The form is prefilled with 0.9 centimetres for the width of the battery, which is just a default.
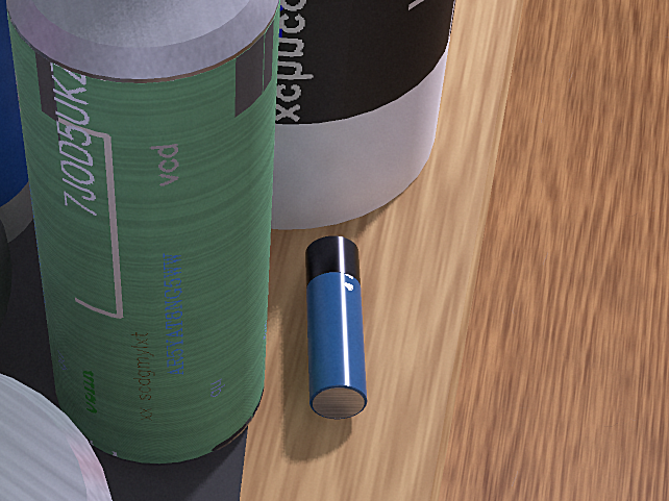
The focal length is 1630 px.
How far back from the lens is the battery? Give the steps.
True size ≈ 1.4 cm
Opposite edges: (307, 328), (361, 326)
Apparent size = √((361 - 307)² + (328 - 326)²) = 54 px
Distance = focal length × true size / apparent size = 1630 × 1.4 / 54 = 42.3 cm
